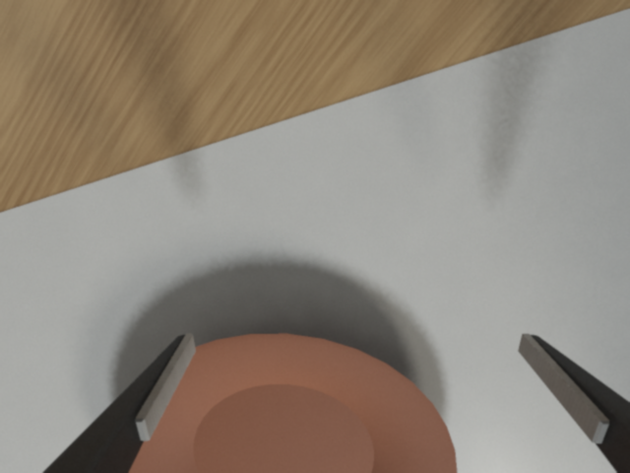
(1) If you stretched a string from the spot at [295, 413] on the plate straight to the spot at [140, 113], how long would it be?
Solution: I get 133 millimetres.
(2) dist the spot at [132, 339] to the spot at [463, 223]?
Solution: 141 millimetres or so.
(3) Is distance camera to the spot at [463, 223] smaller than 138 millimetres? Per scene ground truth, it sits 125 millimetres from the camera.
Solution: Yes
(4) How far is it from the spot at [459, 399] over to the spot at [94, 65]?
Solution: Straight line: 190 millimetres.
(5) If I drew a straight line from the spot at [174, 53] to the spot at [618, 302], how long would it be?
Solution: Straight line: 187 millimetres.
